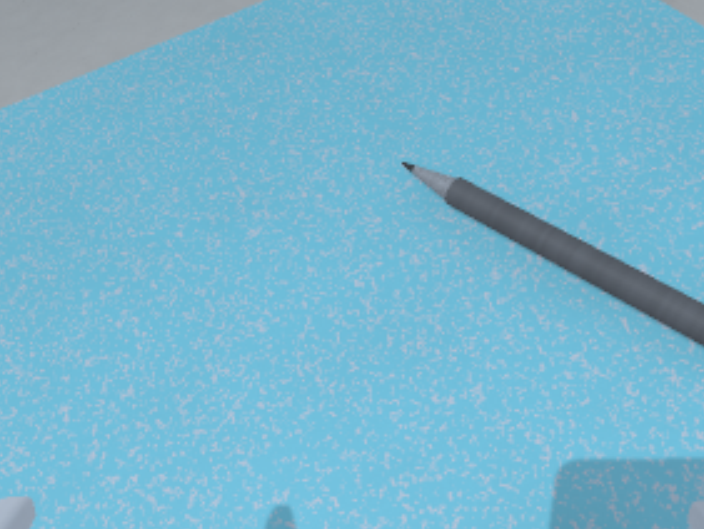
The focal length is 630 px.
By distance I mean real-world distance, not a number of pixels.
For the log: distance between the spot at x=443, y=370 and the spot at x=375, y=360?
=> around 1.6 cm
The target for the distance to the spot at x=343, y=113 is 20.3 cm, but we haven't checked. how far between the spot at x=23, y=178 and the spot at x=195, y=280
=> around 8.3 cm
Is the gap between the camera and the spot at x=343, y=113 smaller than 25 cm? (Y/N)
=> Y
